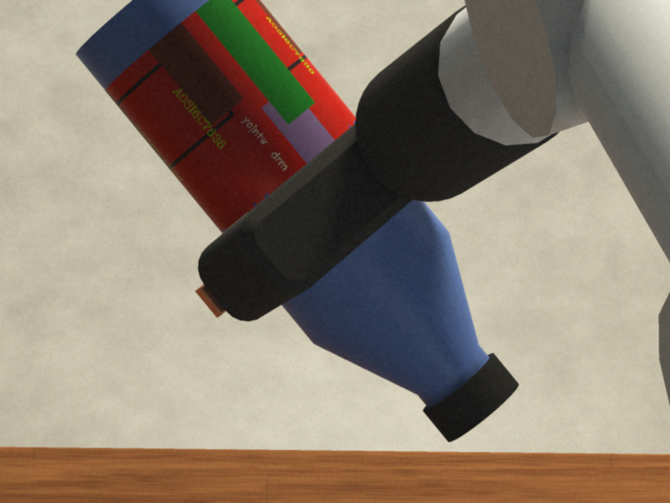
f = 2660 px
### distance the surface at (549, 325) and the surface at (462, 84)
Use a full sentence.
The Euclidean distance from the surface at (549, 325) to the surface at (462, 84) measures 1.549 m.

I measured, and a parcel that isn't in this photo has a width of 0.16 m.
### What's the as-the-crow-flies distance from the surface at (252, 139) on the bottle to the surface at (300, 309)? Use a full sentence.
The 3D distance between the surface at (252, 139) on the bottle and the surface at (300, 309) comes to 0.058 m.

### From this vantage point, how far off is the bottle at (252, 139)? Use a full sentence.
Measured from the camera, the bottle at (252, 139) is 0.835 m away.

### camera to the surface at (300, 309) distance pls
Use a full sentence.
The range from the camera to the surface at (300, 309) is 0.851 m.

